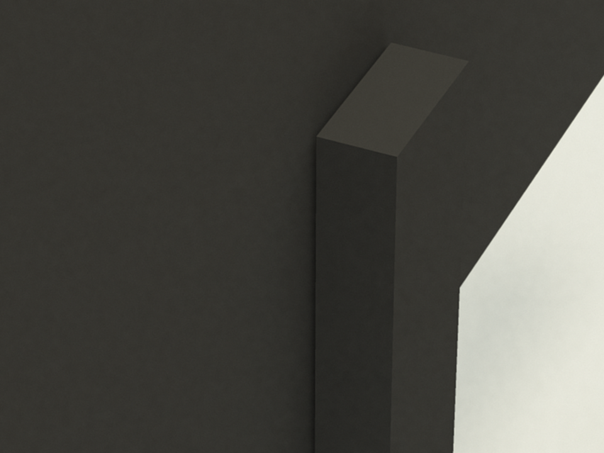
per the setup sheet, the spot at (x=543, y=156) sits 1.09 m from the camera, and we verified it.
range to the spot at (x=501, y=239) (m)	1.292
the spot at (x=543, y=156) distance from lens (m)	1.09
